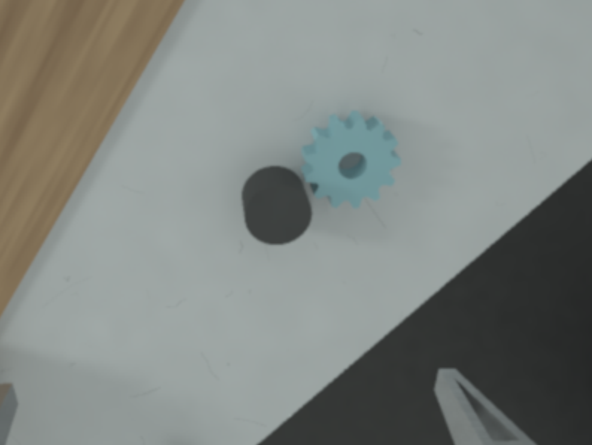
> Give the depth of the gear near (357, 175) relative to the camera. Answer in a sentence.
The gear near (357, 175) has a depth from the camera of 21.6 cm.
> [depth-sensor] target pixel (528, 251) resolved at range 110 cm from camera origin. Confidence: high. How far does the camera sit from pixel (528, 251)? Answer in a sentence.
The camera sees pixel (528, 251) at a depth of 110 cm.
